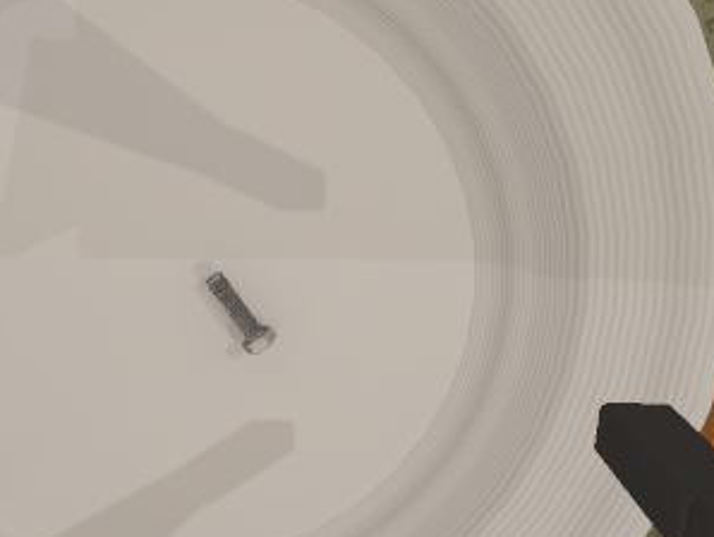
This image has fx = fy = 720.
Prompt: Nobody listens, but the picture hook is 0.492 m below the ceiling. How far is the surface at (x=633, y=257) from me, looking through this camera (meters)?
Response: 0.148

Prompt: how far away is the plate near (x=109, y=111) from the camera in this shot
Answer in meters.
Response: 0.133

